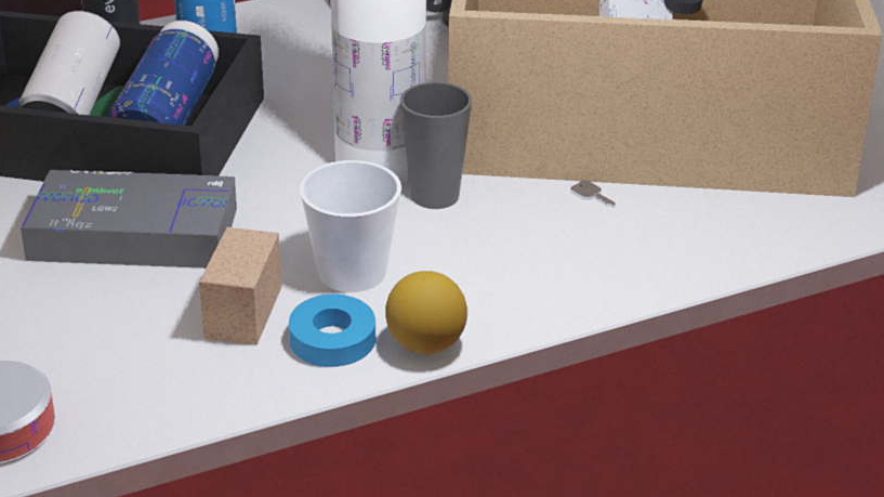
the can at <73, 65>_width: 6.6 centimeters
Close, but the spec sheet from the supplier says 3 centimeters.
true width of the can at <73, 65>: 3 centimeters
